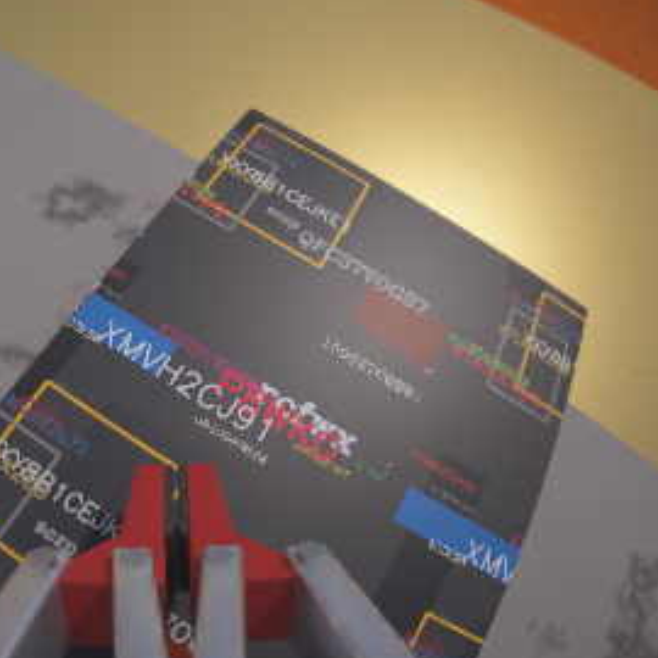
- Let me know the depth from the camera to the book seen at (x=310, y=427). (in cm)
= 16.2
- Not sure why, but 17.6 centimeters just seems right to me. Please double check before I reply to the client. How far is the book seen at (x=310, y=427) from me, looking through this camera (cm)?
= 16.2
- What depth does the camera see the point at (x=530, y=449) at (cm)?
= 18
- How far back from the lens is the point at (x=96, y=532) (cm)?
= 13.3
